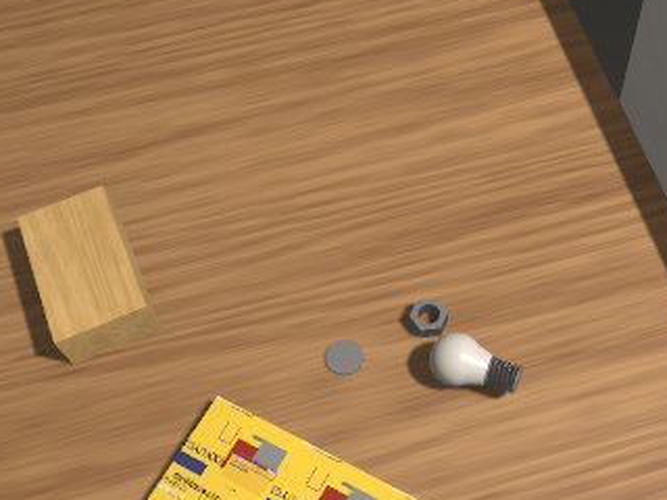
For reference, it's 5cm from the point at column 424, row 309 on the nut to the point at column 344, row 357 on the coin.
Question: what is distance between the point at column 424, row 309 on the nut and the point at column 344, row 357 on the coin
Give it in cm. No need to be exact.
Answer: 5cm

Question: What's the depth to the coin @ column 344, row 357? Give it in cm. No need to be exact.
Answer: 48cm

